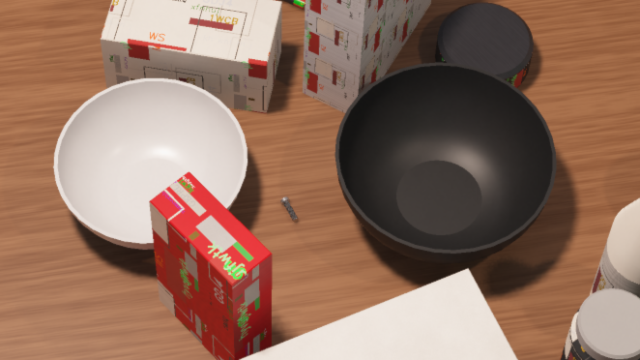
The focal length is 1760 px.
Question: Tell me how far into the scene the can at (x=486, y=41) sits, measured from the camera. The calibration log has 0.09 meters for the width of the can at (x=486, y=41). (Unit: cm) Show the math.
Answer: True size = 9.0 cm (as stated)
Edge pixels: (441, 25), (532, 53)
Apparent size = √((532 − 441)² + (53 − 25)²) = 95 px
Distance from the camera = focal length × true size / apparent size = 1760 × 9.0 / 95 = 166.7 cm
